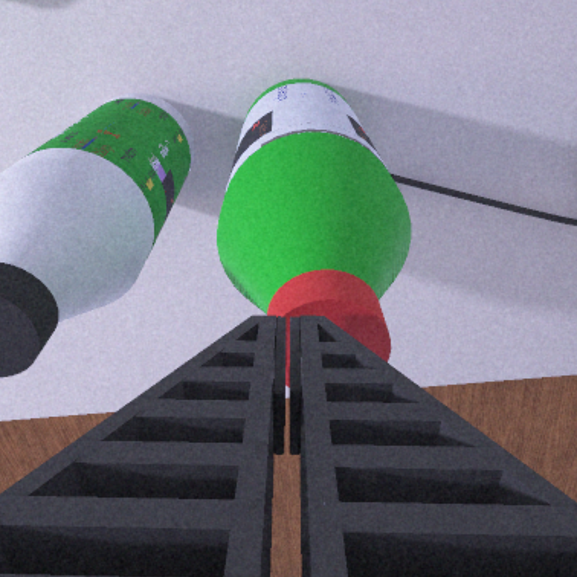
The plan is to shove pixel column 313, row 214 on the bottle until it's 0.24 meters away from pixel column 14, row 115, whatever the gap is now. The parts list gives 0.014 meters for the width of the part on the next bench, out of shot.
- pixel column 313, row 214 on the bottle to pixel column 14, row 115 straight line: 0.218 meters
